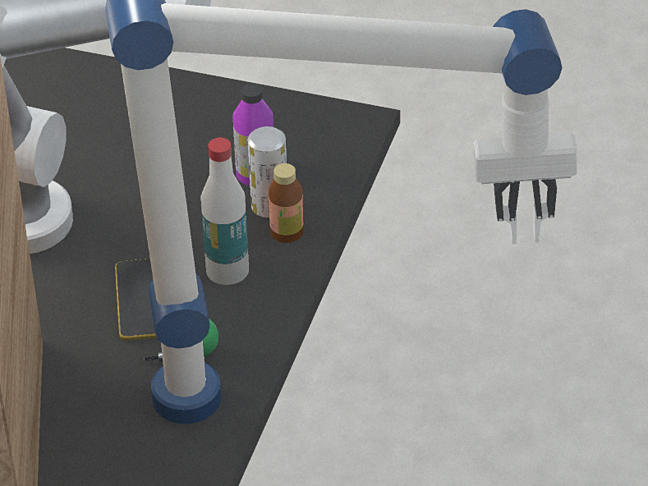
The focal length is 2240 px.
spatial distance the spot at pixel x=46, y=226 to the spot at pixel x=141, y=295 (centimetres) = 18
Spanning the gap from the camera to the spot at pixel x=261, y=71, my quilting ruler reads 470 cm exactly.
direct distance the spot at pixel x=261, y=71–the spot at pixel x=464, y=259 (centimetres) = 70
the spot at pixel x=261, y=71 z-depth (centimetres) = 470
